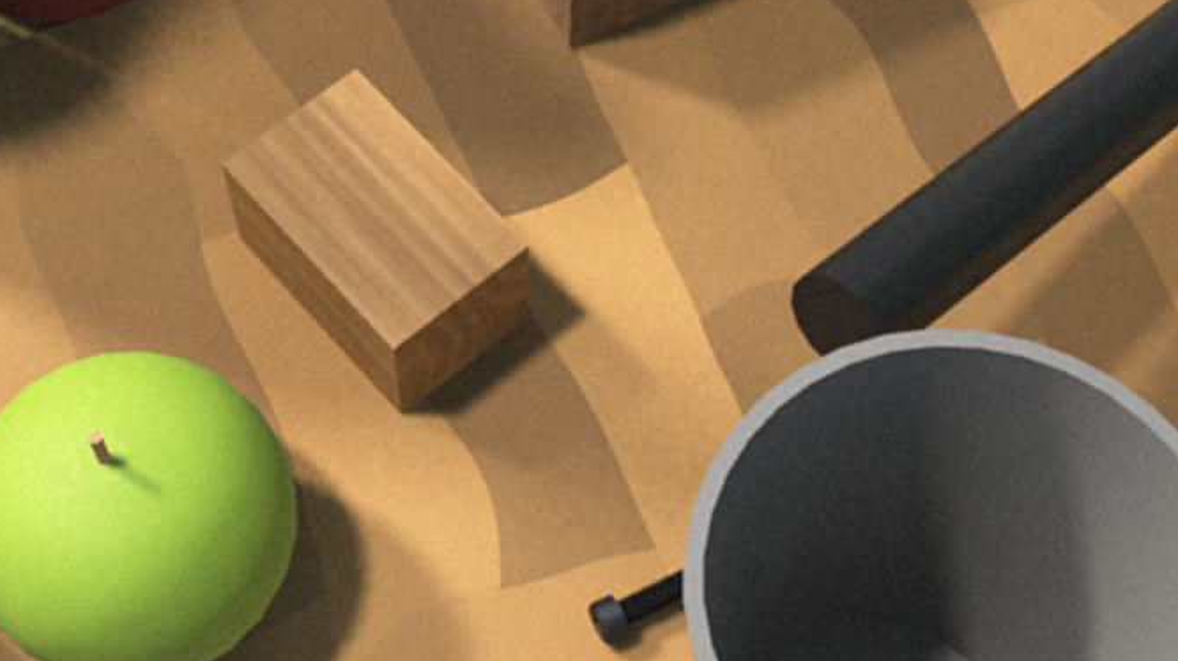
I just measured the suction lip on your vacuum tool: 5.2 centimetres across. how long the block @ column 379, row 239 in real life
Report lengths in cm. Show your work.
Distance from the camera ≈ 45.3 cm
Edge pixels: (278, 125), (484, 351)
Size in pixels = √((484 - 278)² + (351 - 125)²) = 306 px
Focal length ≈ 2160 px
Physical size = distance from the camera × size in pixels / focal length = 45.3 × 306 / 2160 = 6.4 cm
